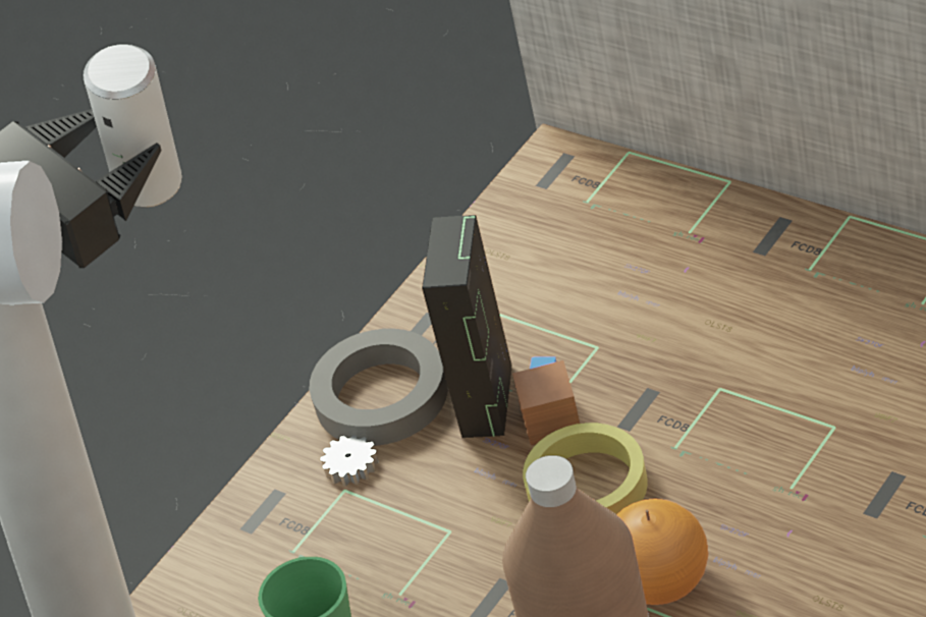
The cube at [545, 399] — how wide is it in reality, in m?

0.04 metres

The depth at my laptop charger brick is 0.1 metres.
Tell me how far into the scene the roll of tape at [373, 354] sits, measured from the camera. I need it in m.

2.21 metres

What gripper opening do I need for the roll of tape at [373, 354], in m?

0.11 metres

